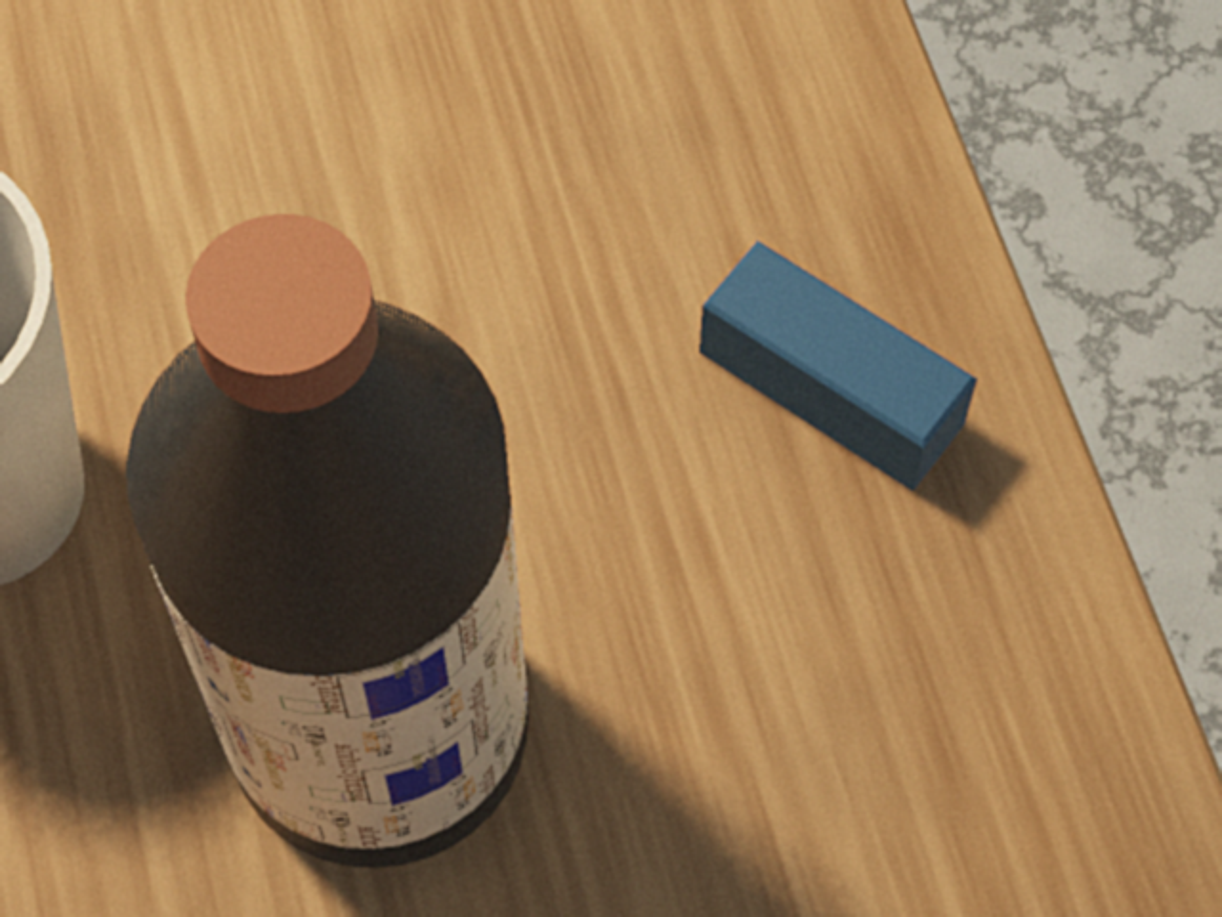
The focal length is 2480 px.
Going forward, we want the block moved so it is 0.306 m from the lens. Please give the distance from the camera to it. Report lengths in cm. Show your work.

Physical size ≈ 3.2 cm
Endpoints: (799, 418), (867, 312)
Apparent size = √((867 - 799)² + (418 - 312)²) = 126 px
Distance = focal length × physical size / apparent size = 2480 × 3.2 / 126 = 63.0 cm
